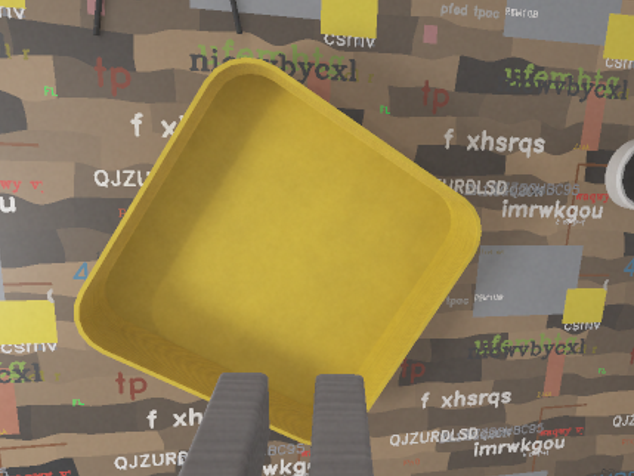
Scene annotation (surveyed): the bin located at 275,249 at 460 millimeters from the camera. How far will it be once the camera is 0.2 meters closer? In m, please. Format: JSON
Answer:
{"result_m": 0.26}
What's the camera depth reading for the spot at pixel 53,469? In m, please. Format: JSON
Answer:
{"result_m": 0.494}
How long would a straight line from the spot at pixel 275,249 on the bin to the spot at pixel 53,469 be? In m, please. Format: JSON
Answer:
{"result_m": 0.356}
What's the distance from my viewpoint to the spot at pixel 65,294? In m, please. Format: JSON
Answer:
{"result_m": 0.449}
